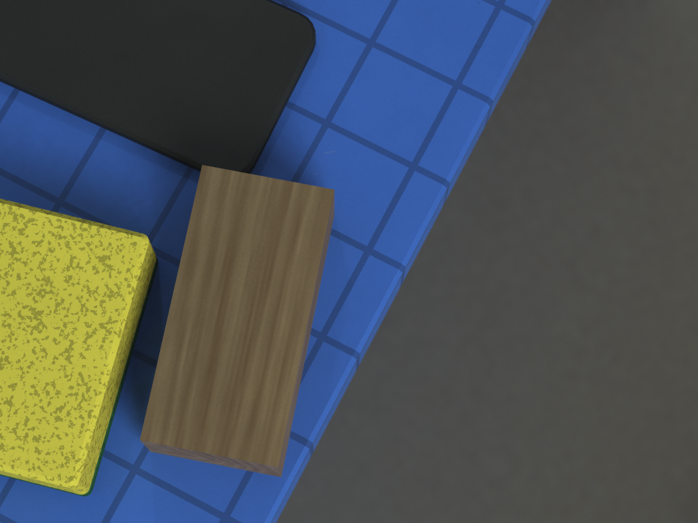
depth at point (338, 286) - 59.6cm
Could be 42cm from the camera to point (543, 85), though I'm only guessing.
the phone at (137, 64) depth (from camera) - 60.9cm
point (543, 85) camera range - 158.5cm
